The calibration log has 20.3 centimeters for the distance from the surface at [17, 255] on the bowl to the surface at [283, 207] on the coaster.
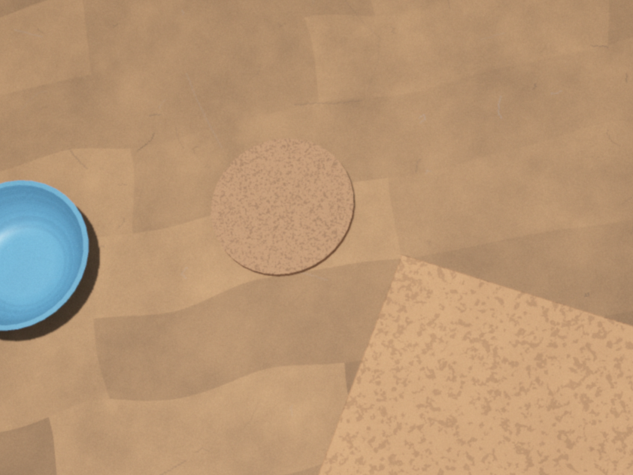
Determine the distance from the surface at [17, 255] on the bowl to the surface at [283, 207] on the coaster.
20.3 centimeters.
